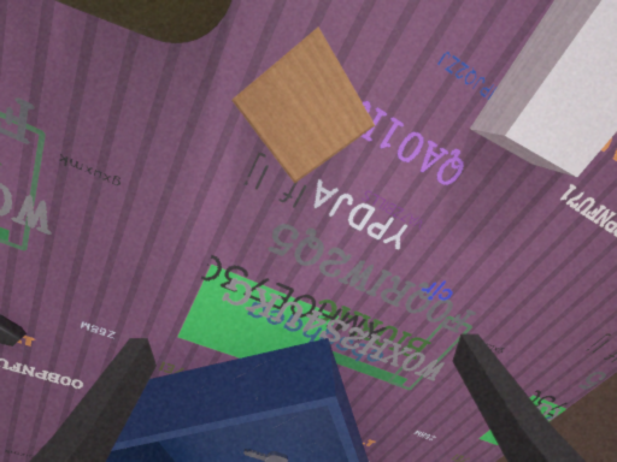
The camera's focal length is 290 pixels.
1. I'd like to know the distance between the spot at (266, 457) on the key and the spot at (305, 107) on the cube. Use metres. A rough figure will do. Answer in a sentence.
The Euclidean distance from the spot at (266, 457) on the key to the spot at (305, 107) on the cube measures 0.33 m.
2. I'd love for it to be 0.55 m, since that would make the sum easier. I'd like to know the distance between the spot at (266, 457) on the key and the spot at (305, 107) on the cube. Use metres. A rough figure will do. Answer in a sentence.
Going straight from the spot at (266, 457) on the key to the spot at (305, 107) on the cube covers 0.33 m.
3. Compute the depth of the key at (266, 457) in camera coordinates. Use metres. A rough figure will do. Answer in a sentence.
The depth of the key at (266, 457) is 0.29 m.
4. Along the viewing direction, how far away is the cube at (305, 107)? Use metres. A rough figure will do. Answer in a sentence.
The camera is separated from the cube at (305, 107) by 0.12 m.
